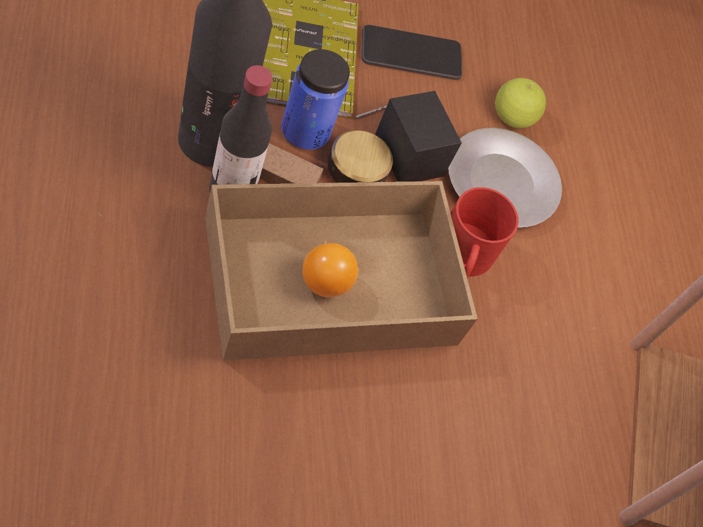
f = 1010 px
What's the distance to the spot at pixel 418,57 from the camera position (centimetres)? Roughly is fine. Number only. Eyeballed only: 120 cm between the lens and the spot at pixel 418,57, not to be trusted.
150
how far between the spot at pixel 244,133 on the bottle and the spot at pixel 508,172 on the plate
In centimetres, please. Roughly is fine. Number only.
44
